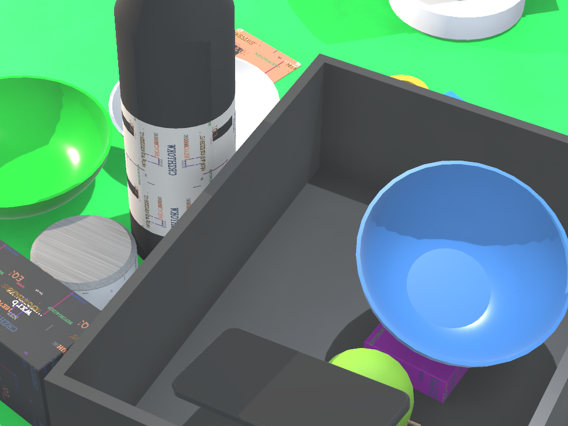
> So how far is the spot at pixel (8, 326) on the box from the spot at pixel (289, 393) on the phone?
roughly 21 centimeters
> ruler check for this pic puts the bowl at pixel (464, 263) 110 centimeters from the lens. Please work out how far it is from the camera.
110 centimeters.
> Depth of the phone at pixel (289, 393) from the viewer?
The depth is 96 centimeters.
